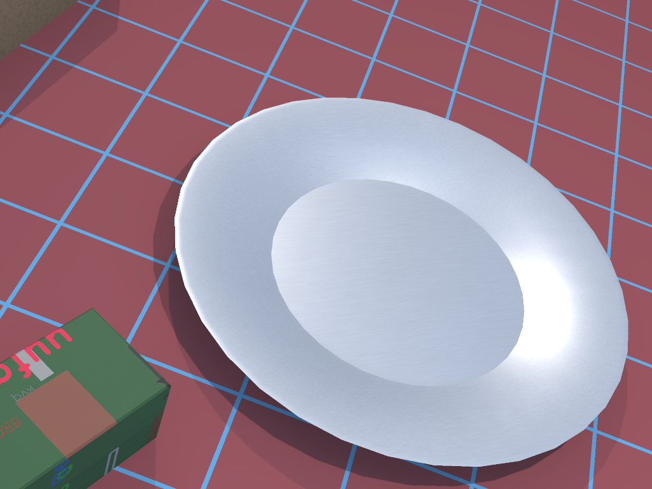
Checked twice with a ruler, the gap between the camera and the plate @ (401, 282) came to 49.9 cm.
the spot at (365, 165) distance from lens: 54.5 cm
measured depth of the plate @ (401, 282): 49.9 cm
